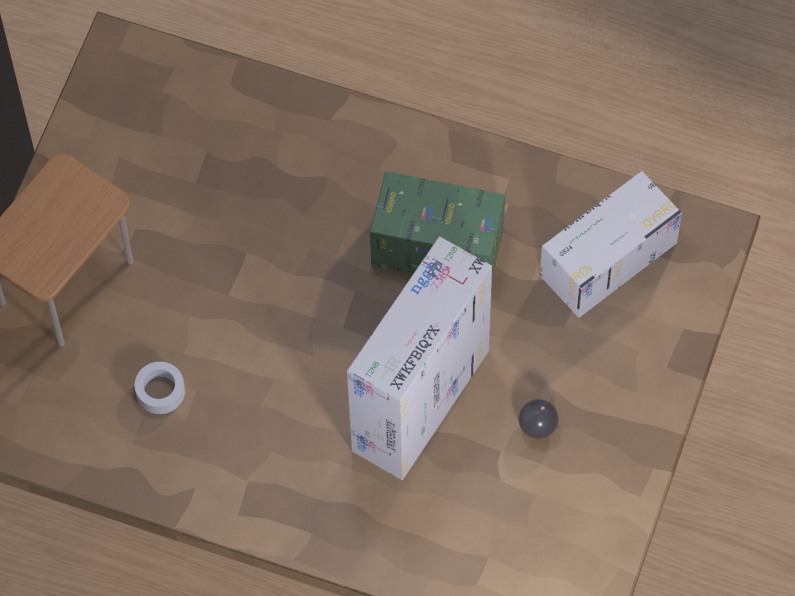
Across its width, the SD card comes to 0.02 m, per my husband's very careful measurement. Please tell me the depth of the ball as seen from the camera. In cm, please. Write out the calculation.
Real span ≈ 3.8 cm
Endpoints: (524, 405), (552, 432)
Span in pixels = √((552 − 524)² + (432 − 405)²) = 39 px
Focal length ≈ 3210 px
Depth = focal length × real span ÷ span in pixels = 3210 × 3.8 ÷ 39 = 312.8 cm
